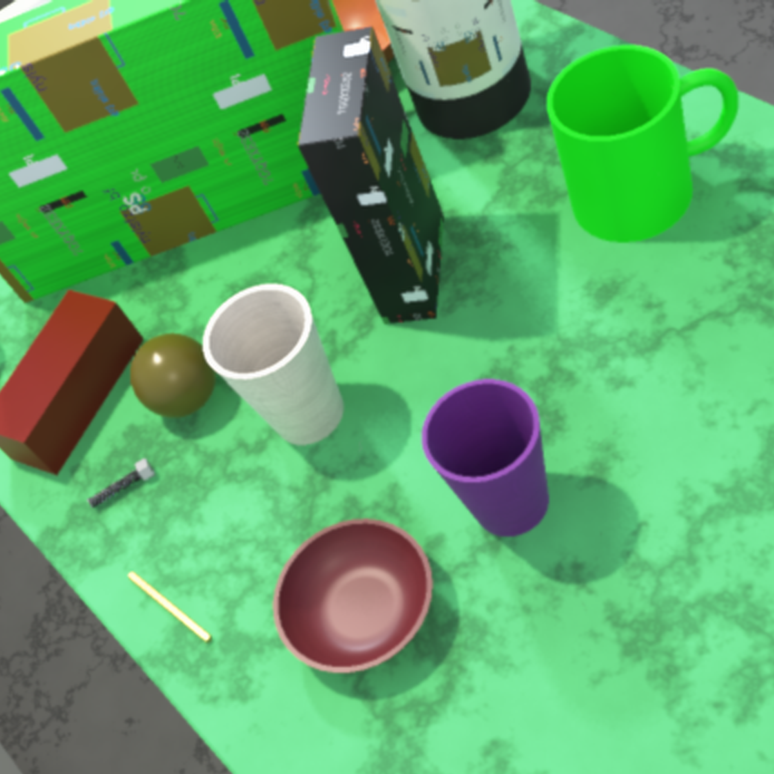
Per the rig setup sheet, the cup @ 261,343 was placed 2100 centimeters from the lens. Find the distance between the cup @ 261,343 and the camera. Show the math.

2100 centimeters can't be right, so I'll go by the picture.
True size ≈ 6.1 cm
Edges: (245, 400), (316, 330)
Apparent size = √((316 - 245)² + (400 - 330)²) = 100 px
Focal length ≈ 1230 px
Distance from the camera = focal length × true size / apparent size = 1230 × 6.1 / 100 = 75.0 cm
